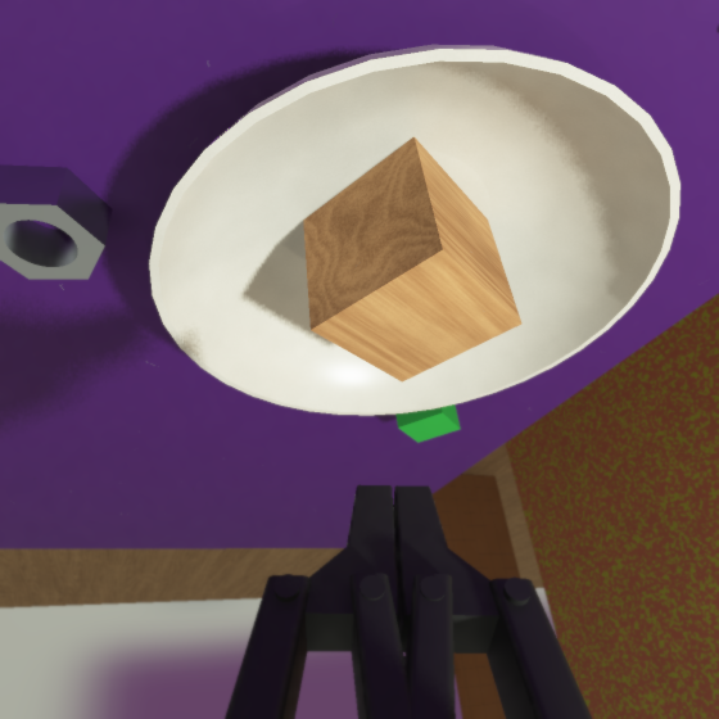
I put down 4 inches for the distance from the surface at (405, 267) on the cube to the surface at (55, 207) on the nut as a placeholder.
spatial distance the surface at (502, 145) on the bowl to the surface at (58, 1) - 6 inches
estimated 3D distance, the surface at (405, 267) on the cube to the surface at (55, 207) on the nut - 5 inches
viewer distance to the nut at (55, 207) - 7 inches
